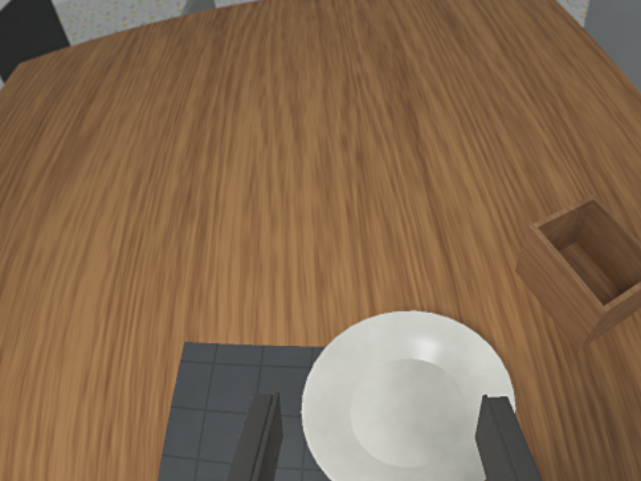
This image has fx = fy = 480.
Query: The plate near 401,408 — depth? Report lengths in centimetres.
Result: 35.6 centimetres.
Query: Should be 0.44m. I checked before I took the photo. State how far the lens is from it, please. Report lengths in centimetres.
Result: 44 centimetres.
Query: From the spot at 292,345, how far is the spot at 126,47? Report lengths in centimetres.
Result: 88.7 centimetres.
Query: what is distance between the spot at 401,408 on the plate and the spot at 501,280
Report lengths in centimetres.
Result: 19 centimetres.
